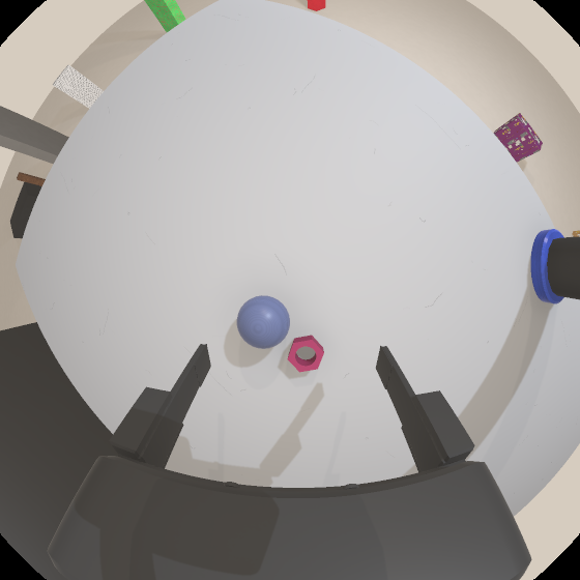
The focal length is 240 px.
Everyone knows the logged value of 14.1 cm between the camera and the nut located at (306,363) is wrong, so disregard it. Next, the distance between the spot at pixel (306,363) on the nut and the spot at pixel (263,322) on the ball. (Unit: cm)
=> 5.9
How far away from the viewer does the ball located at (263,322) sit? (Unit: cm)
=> 15.4
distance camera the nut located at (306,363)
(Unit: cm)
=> 18.7
